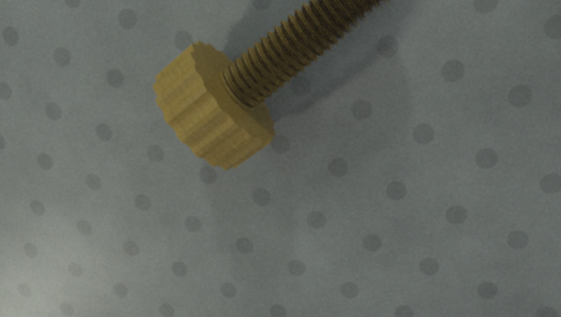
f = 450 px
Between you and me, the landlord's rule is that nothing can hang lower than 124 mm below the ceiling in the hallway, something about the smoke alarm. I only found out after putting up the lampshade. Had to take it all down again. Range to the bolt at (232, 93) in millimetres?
~168 mm
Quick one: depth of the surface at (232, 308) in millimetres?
~235 mm
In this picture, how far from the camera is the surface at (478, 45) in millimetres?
~175 mm
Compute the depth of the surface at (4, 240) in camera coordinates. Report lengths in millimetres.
~256 mm
